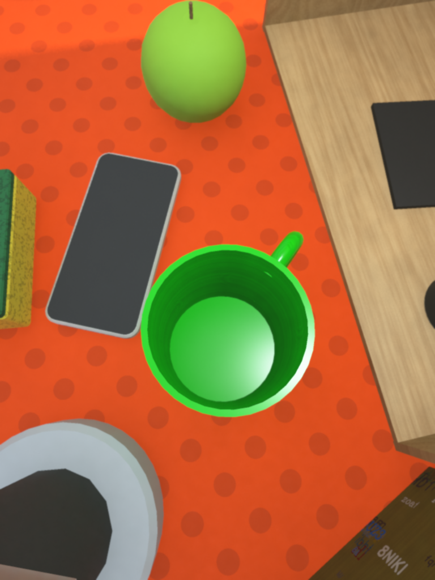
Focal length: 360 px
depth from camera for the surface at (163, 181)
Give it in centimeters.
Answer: 28.5
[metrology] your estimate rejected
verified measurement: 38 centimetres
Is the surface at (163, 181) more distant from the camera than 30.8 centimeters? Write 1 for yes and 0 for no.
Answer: 1
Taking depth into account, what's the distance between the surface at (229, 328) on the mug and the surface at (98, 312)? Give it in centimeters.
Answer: 12.7
